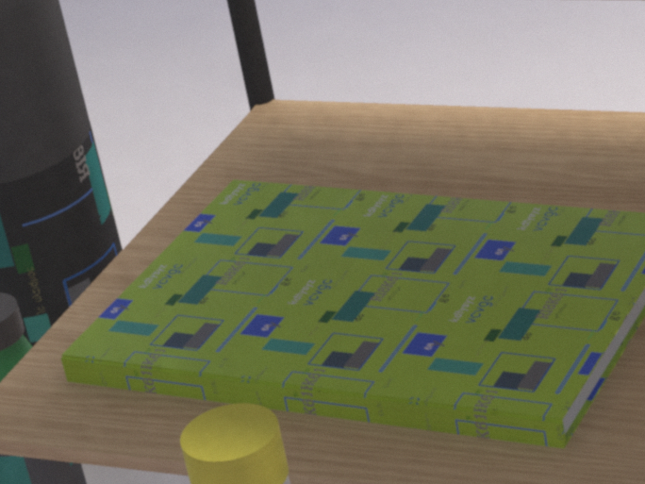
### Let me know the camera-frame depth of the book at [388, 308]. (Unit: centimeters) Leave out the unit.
74.9

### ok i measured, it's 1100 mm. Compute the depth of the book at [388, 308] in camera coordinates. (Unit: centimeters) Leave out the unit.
110

